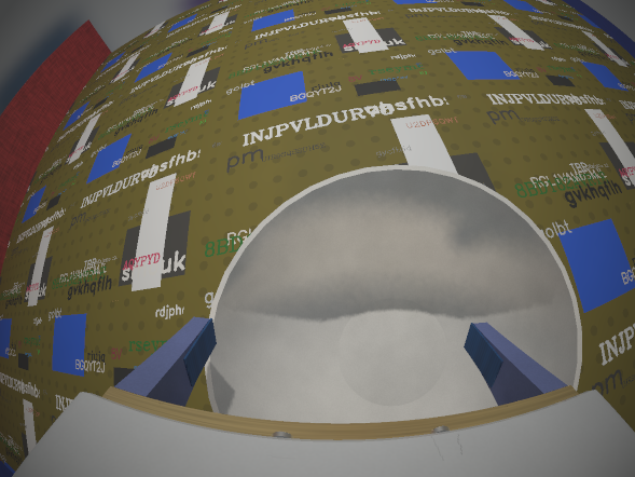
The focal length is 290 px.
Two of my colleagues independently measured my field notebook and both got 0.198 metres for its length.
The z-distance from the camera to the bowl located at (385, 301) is 0.175 metres.
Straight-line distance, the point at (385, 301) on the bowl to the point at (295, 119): 0.195 metres.
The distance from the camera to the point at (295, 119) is 0.267 metres.
